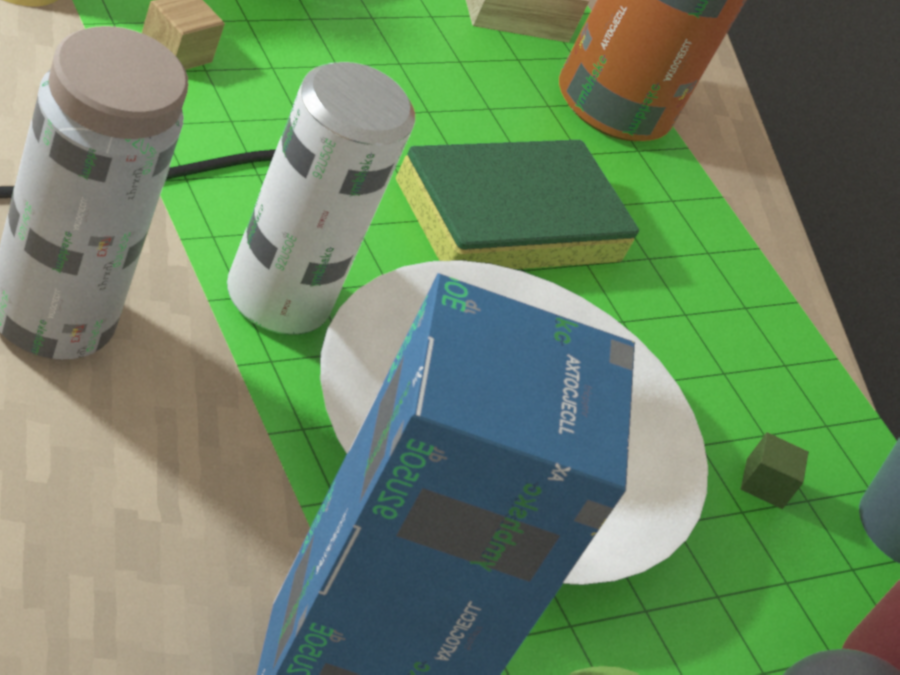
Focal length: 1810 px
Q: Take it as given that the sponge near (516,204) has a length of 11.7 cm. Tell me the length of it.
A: 11.7 cm
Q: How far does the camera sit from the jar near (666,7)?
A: 99.2 cm
